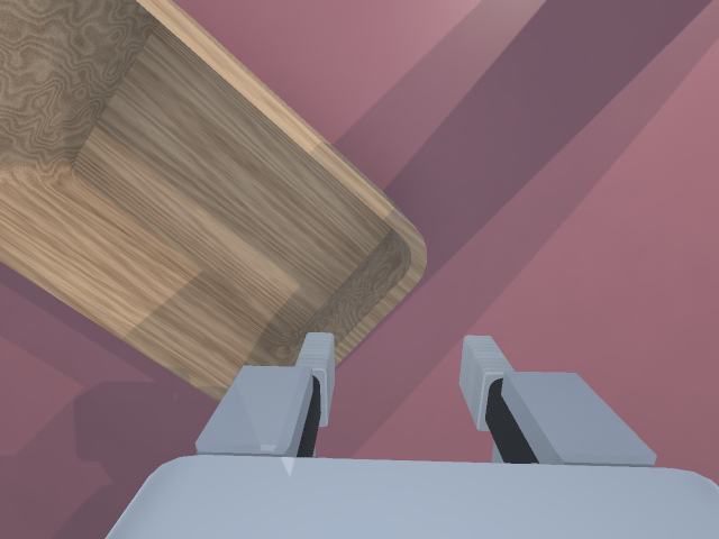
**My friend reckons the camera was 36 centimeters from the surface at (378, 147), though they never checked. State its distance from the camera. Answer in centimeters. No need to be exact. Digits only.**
22

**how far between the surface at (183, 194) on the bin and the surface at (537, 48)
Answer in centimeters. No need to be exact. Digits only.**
23

